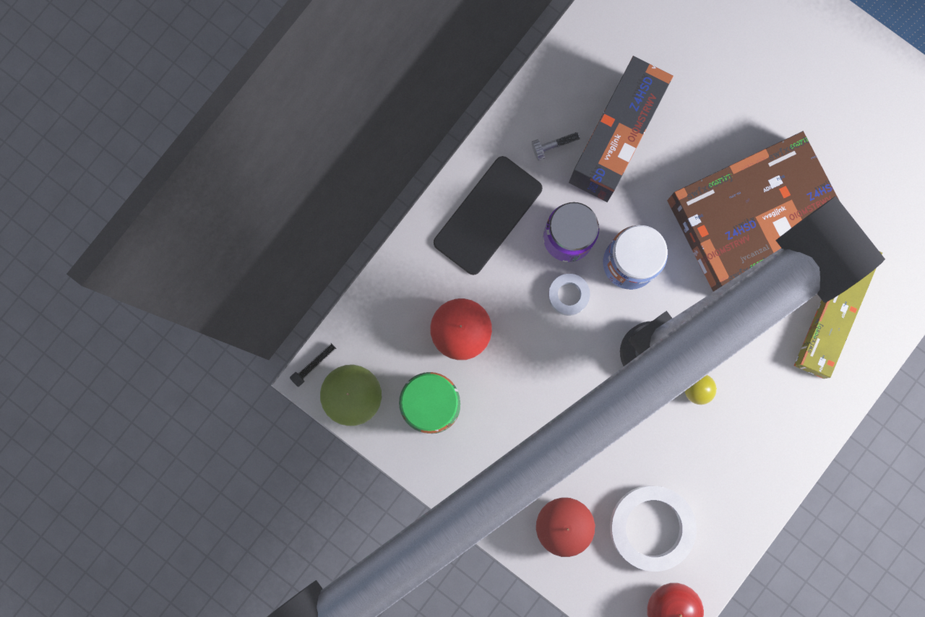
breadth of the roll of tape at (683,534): 0.4 ft
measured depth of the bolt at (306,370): 5.5 ft
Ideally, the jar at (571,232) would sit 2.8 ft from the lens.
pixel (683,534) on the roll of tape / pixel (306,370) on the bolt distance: 1.8 ft
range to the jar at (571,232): 5.3 ft
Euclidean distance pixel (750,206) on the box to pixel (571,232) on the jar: 0.8 ft
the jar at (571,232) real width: 0.2 ft
